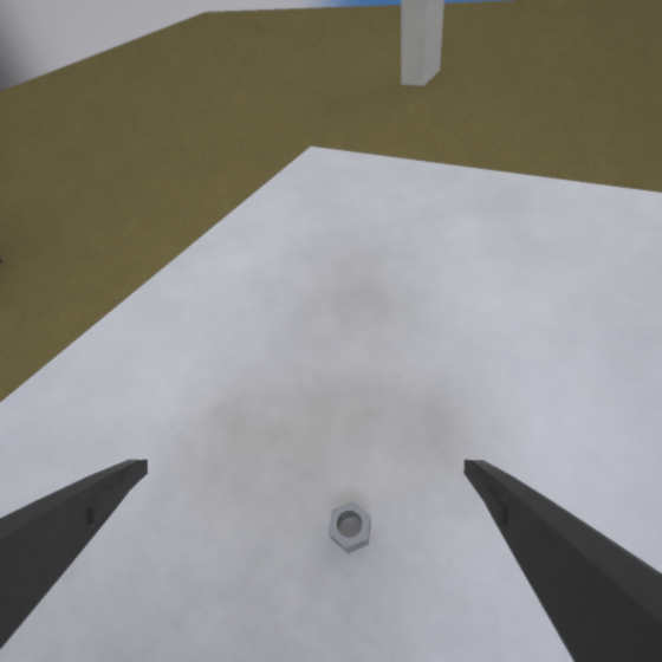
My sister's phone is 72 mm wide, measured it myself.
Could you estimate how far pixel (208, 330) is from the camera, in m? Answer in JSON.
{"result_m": 0.269}
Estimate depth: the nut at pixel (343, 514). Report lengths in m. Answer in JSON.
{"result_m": 0.175}
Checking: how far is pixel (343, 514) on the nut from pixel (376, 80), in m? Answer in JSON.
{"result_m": 2.873}
